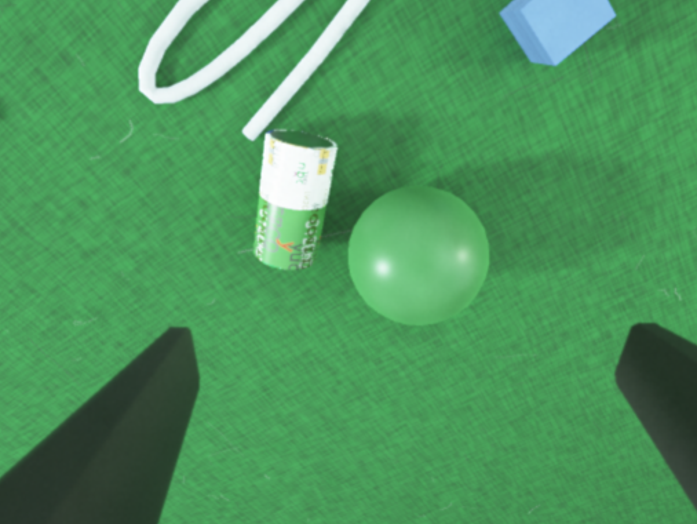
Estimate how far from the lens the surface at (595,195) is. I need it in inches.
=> 9.2 inches.
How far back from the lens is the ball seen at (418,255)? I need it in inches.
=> 7.1 inches.
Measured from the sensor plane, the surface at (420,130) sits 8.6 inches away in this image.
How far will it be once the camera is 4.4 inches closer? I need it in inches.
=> 4.2 inches.
